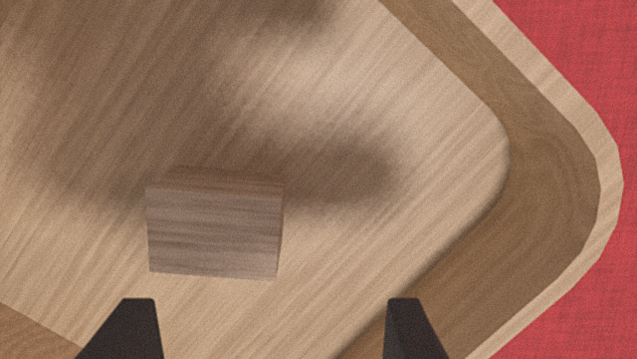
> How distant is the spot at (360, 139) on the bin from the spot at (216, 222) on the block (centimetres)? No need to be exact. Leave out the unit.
8
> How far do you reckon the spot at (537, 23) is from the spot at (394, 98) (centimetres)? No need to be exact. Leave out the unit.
7
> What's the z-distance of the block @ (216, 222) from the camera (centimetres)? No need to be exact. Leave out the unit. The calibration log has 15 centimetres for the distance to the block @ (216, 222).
15
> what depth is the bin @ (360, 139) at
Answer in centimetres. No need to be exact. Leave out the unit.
18
